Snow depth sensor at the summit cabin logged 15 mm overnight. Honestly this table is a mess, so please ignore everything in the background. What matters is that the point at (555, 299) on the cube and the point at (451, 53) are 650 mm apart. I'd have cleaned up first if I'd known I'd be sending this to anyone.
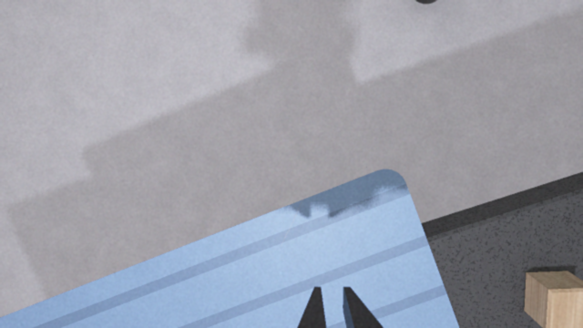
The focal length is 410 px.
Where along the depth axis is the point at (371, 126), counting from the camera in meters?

0.759

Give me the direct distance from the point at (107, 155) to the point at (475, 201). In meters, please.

0.709

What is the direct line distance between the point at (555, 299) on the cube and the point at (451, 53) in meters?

0.65

